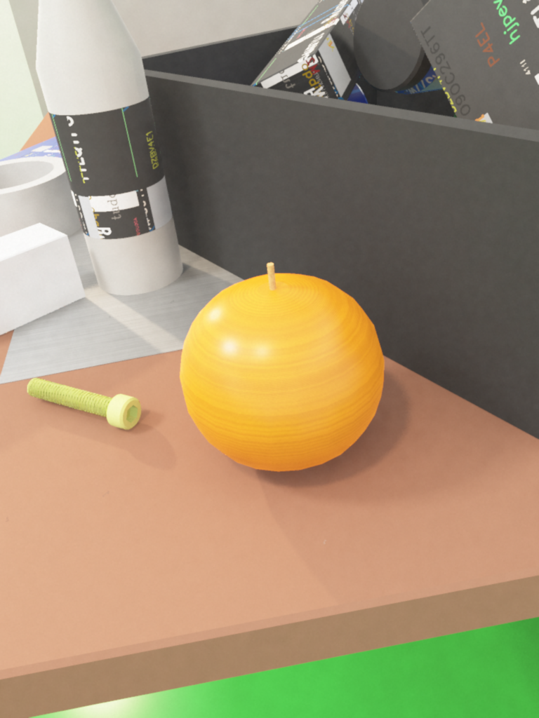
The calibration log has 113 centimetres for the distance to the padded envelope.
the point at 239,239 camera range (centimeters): 39
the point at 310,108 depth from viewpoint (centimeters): 29
